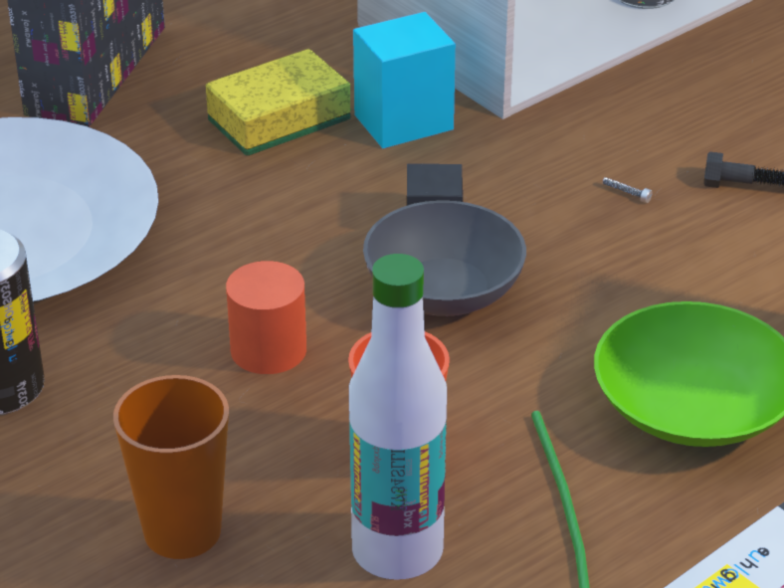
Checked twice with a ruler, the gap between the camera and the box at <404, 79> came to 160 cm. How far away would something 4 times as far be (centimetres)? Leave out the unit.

640

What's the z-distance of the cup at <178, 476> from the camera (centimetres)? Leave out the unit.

121

